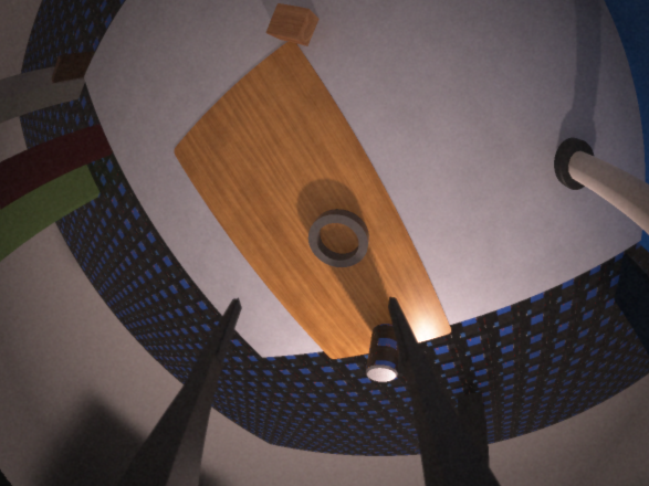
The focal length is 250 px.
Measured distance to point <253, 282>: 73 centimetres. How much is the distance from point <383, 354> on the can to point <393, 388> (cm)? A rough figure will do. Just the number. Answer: 226
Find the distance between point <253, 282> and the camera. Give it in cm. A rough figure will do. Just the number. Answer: 73
